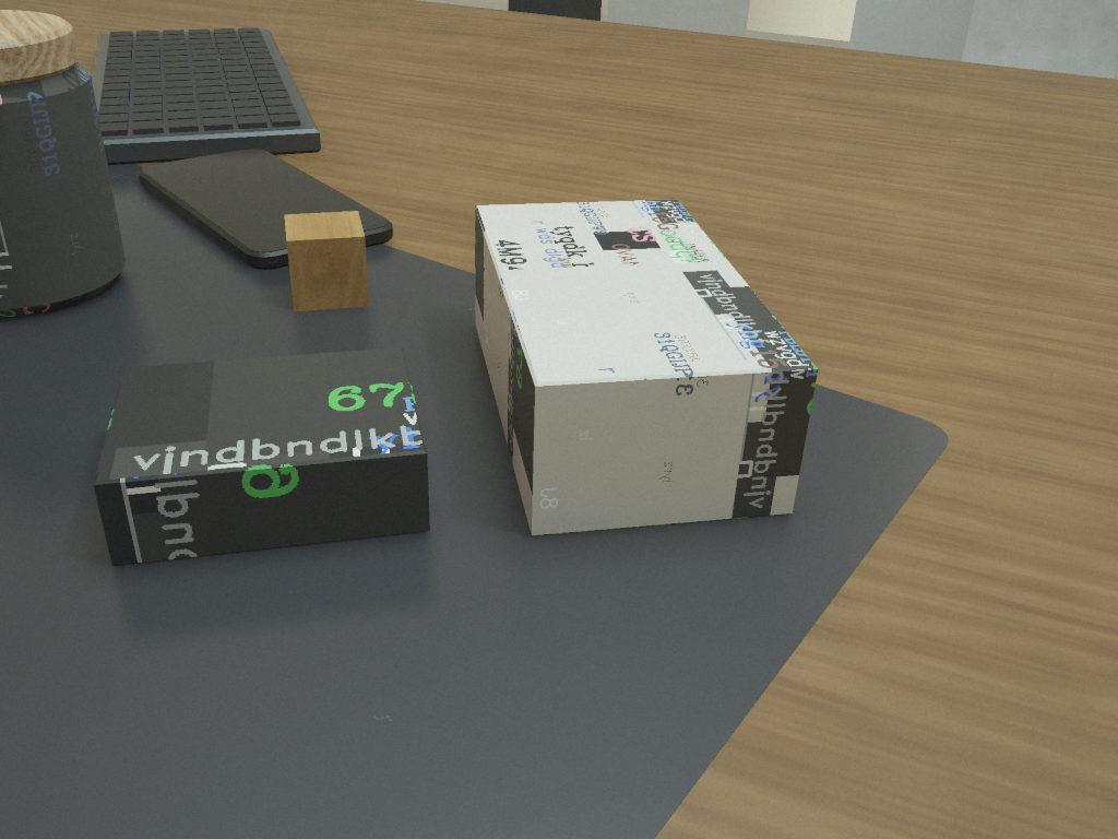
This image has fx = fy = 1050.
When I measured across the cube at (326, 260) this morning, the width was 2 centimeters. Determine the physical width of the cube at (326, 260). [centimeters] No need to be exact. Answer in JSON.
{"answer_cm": 2}
